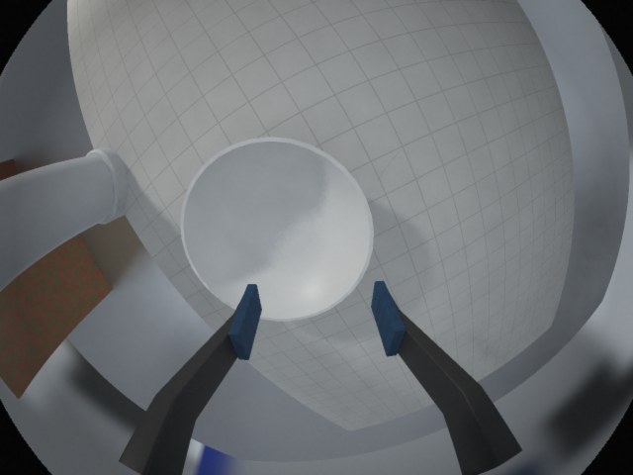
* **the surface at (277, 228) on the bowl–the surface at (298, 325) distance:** 123 millimetres
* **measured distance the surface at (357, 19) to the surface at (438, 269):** 266 millimetres
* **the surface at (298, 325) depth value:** 246 millimetres
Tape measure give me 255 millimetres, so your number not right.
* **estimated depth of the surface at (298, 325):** 255 millimetres
